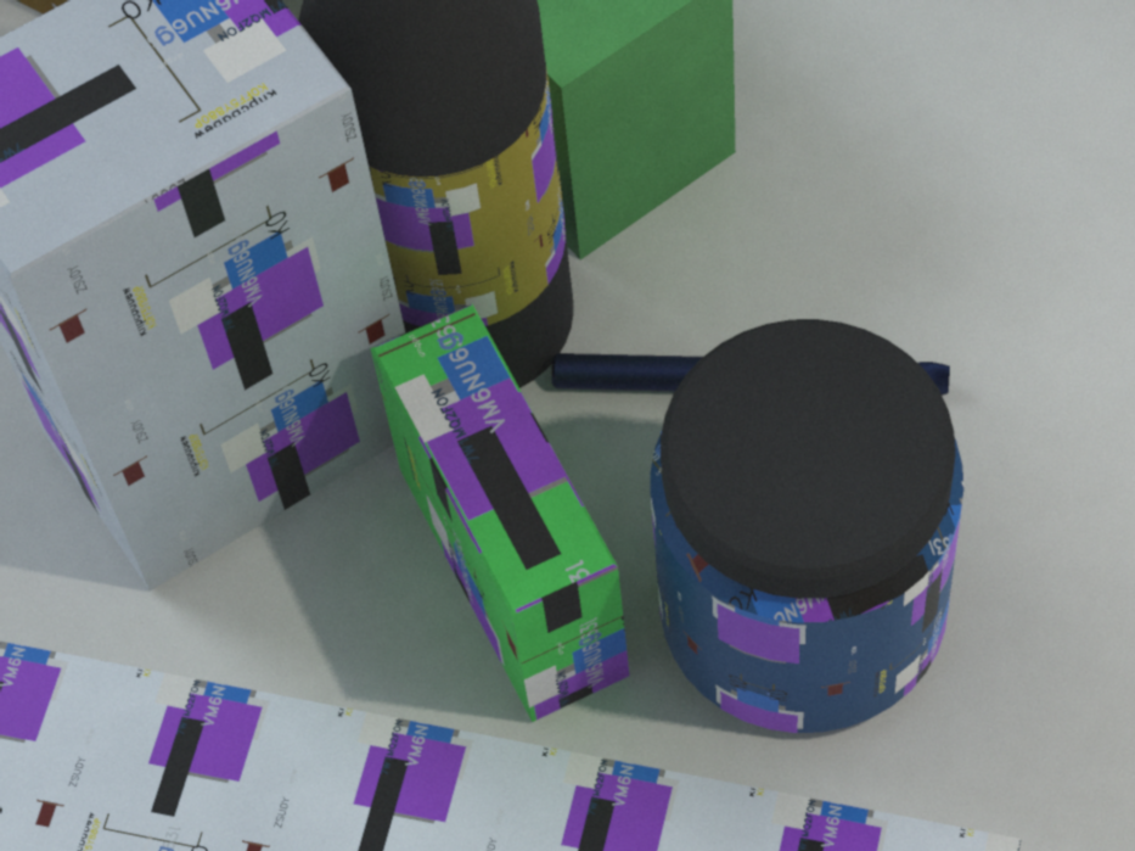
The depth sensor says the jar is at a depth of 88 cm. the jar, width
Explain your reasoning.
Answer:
Distance from the camera = 88.0 cm, as given
Opposite edges: (653, 525), (957, 525)
Span in the image = 957 - 653 = 304 px
Focal length ≈ 2860 px
True span = distance from the camera × span in the image / focal length = 88.0 × 304 / 2860 = 9.4 cm
